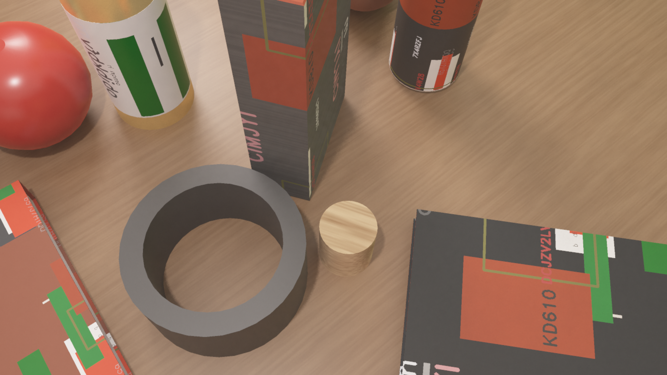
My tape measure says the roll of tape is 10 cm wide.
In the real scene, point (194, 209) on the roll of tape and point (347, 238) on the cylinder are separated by 9.7 cm, point to point.
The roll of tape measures 10 cm across.
